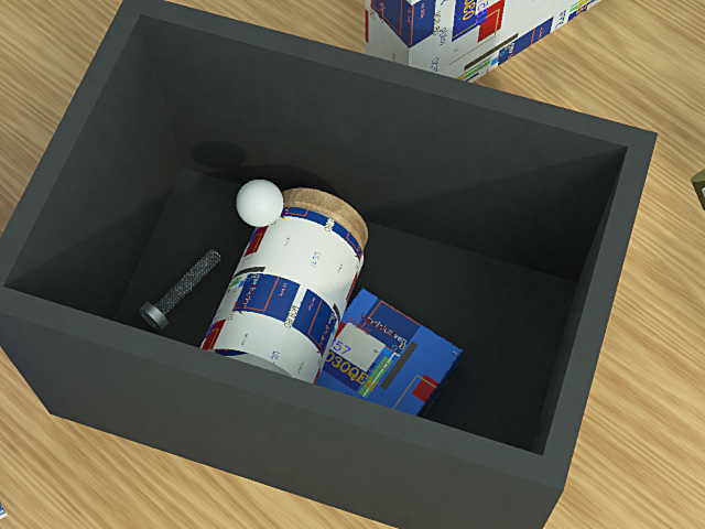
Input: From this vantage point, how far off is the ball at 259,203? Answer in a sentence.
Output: Its depth is about 27.4 inches.
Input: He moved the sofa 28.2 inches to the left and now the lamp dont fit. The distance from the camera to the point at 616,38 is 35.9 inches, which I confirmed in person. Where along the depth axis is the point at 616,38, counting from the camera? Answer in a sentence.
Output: That's given as 35.9 inches.
